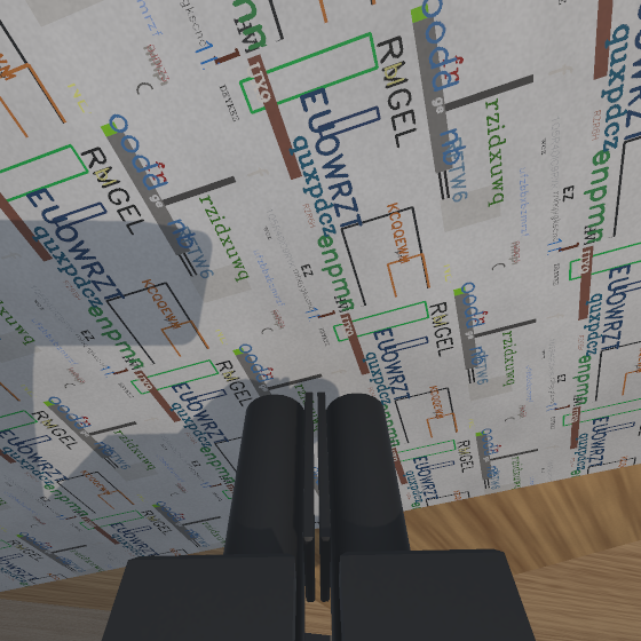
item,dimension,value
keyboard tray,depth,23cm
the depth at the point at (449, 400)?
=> 12.1cm
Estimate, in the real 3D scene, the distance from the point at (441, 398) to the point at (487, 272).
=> 4cm
